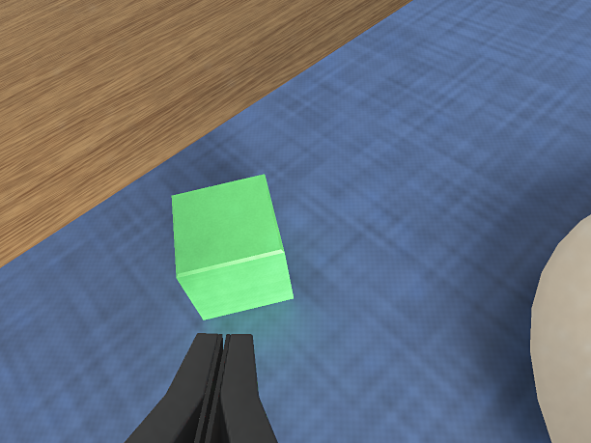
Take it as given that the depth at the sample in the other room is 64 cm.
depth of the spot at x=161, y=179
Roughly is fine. 21 cm
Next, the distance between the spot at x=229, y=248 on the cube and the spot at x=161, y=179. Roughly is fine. 9 cm
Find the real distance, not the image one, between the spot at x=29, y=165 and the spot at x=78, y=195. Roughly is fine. 23 cm
